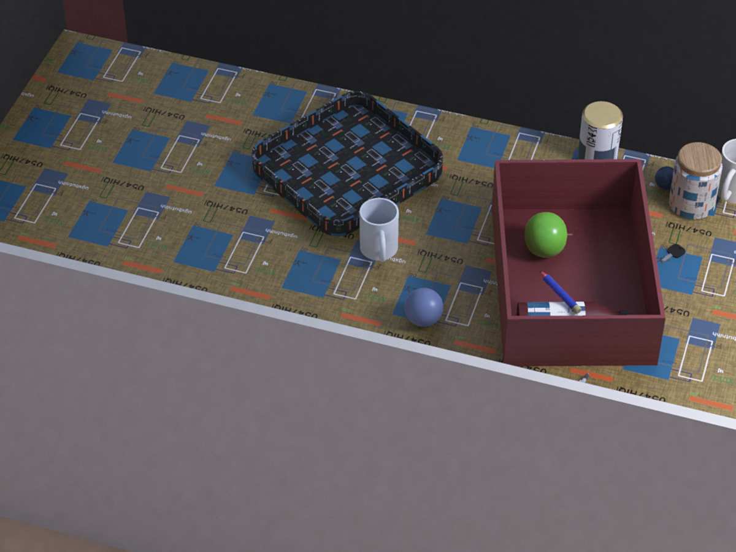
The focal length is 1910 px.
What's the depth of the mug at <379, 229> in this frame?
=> 334 cm
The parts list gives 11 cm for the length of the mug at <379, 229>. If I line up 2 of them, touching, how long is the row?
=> 22 cm
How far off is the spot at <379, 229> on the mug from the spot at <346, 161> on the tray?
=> 27 cm
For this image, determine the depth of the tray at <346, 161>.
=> 355 cm
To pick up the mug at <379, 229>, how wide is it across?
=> 7 cm
